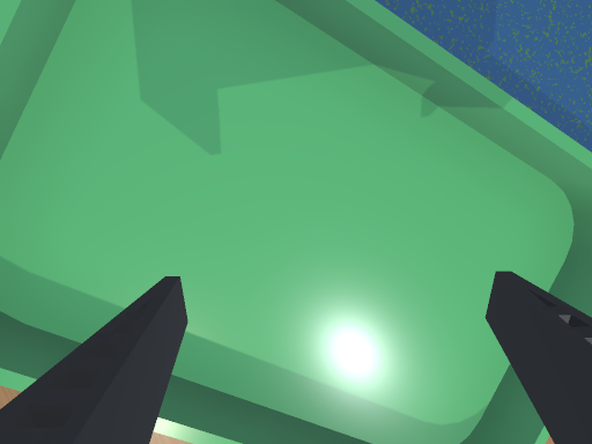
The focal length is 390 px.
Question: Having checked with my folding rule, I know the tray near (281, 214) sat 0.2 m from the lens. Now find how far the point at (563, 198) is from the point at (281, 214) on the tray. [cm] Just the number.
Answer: 17.2

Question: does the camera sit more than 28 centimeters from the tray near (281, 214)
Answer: no

